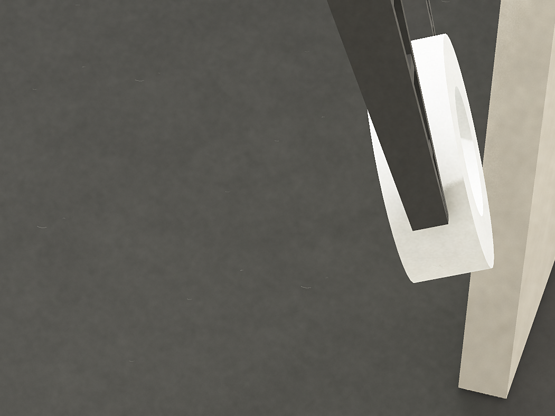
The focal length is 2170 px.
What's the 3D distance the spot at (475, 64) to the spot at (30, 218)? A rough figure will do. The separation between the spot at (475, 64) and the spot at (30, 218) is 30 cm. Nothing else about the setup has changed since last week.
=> 30 cm.
